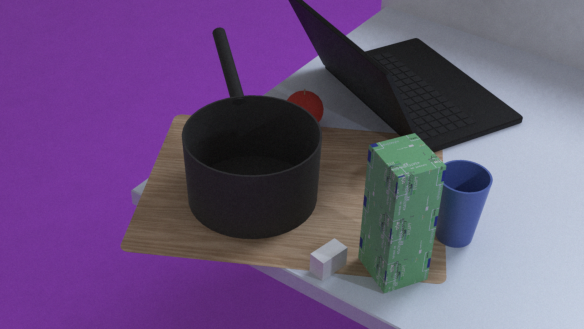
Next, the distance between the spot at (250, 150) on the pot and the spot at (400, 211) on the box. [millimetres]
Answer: 372
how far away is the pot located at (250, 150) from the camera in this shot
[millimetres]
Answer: 1332
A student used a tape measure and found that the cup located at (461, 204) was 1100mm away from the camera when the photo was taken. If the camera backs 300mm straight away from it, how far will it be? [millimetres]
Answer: 1400
